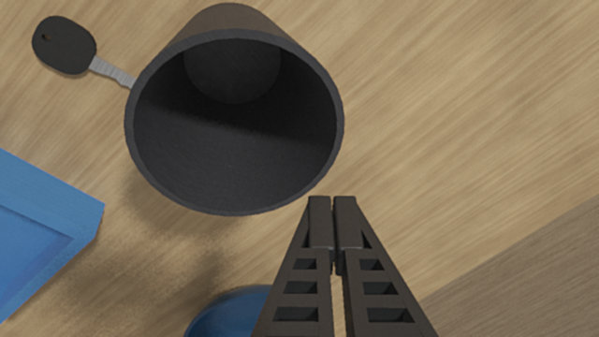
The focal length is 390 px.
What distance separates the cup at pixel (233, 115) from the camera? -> 8.2 inches
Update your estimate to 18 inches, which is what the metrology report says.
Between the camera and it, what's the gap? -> 18 inches
